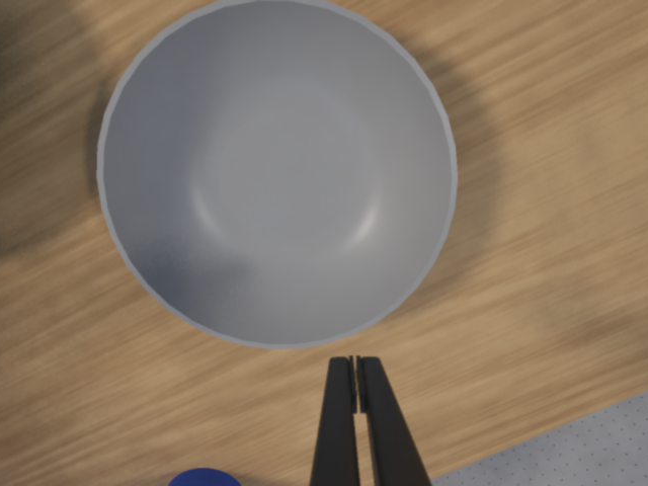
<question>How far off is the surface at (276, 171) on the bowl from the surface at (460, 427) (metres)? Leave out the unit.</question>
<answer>0.224</answer>
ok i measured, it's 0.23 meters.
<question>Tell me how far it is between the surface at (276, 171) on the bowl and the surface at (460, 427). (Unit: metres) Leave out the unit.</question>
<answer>0.23</answer>
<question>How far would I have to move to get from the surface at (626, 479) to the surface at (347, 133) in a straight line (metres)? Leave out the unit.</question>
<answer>0.563</answer>
